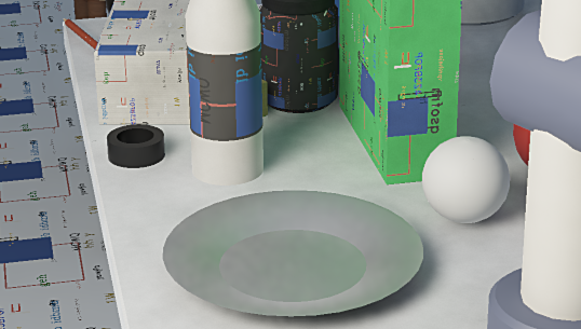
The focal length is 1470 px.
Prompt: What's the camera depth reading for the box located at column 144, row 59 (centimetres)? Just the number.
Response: 129

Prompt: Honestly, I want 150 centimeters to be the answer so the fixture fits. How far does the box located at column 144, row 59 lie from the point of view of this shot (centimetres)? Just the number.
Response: 129

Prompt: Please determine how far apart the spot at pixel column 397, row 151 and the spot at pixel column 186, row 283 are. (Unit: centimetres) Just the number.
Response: 25

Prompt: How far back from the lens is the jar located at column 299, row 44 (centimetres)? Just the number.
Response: 130

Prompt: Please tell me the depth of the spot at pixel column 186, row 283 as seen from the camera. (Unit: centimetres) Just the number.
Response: 103

